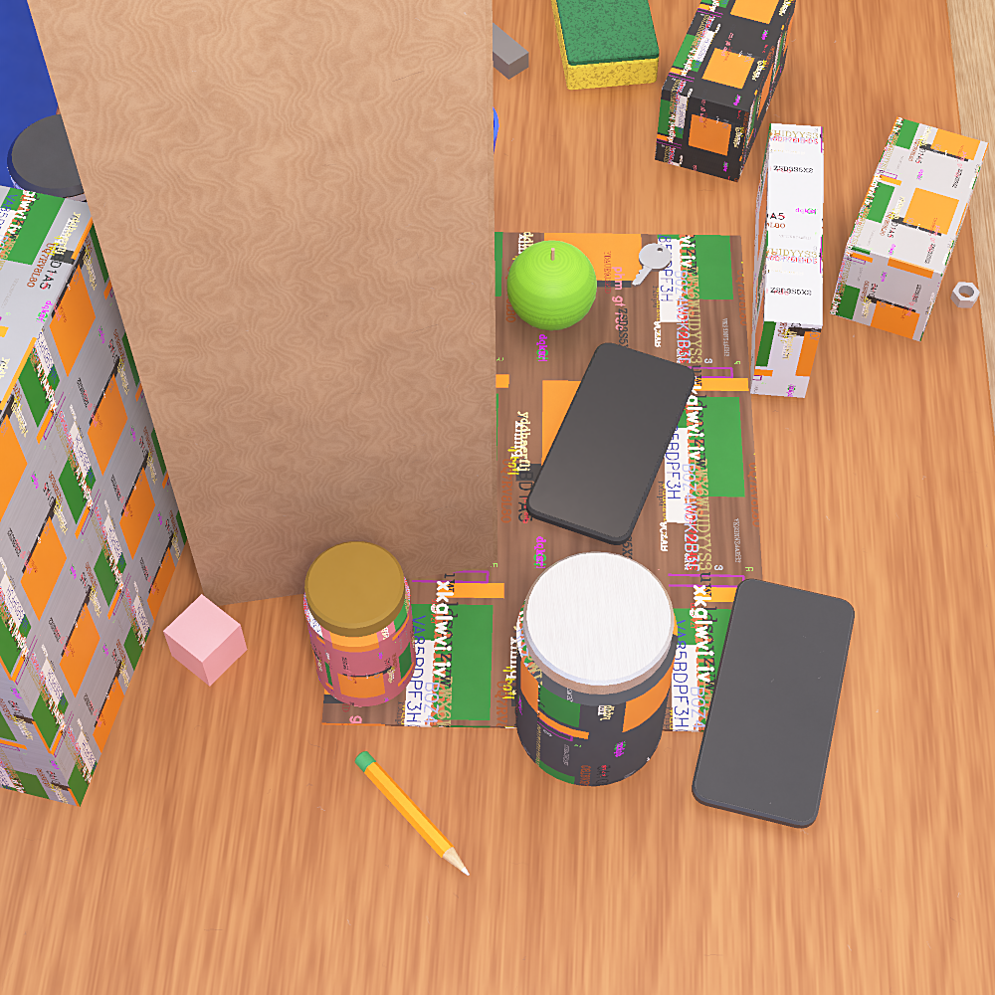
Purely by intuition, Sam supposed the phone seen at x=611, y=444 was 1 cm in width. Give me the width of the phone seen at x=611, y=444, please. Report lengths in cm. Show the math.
Distance from the camera: about 118.0 cm
Opposite edges: (562, 422), (660, 463)
Size in pixels = sqrt((660 - 562)^2 + (463 - 422)^2) = 106 px
Focal length: about 1800 px
Physical size = distance from the camera * size in pixels / focal length = 118.0 * 106 / 1800 = 6.9 cm
